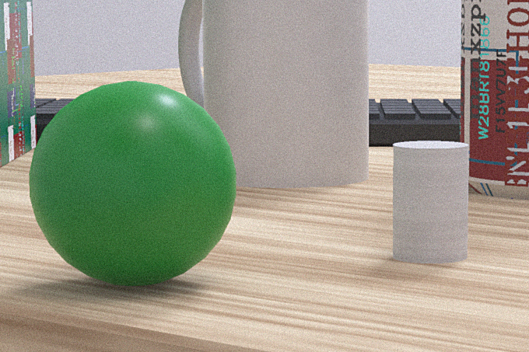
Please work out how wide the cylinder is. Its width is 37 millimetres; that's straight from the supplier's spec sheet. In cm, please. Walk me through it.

Real size = 3.7 cm (your figure)
Answer: 3.7 cm
